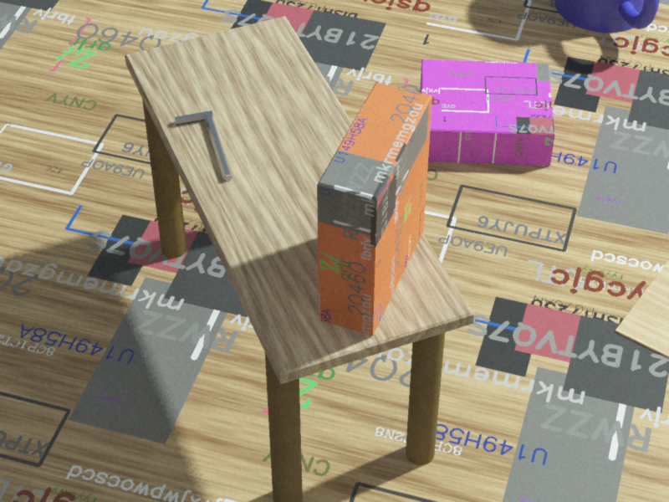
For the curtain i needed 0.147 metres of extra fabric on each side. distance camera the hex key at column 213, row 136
Approx. 0.692 metres

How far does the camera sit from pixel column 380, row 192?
Approx. 0.551 metres

